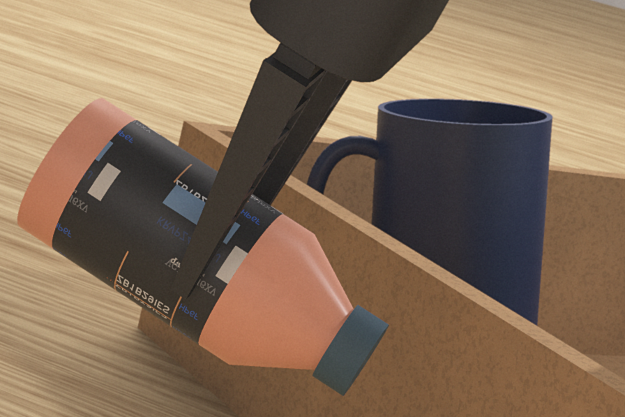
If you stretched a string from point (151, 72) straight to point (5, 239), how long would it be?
717 millimetres
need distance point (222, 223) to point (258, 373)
319 millimetres
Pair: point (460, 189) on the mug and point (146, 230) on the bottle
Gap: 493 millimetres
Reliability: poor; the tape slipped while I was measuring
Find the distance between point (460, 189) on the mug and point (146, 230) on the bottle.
315 millimetres
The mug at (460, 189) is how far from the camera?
929 millimetres
